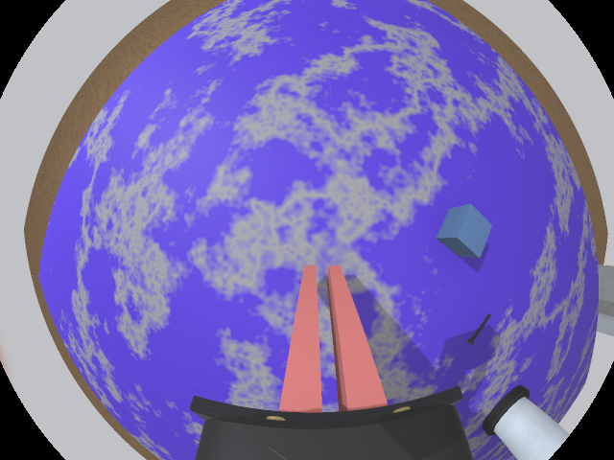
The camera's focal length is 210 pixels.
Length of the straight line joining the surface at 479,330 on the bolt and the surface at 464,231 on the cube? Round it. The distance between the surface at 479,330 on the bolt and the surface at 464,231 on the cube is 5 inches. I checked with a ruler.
5 inches
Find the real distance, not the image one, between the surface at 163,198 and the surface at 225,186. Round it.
3 inches
